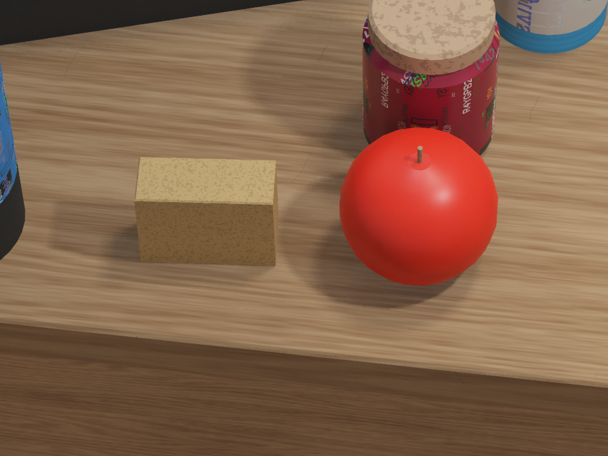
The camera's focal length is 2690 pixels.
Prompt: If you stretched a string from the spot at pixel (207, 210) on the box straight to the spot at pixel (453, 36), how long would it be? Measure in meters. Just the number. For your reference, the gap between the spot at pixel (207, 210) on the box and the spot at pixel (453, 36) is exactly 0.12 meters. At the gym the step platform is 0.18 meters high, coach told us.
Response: 0.12

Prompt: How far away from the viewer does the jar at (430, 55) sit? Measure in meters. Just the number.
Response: 1.06

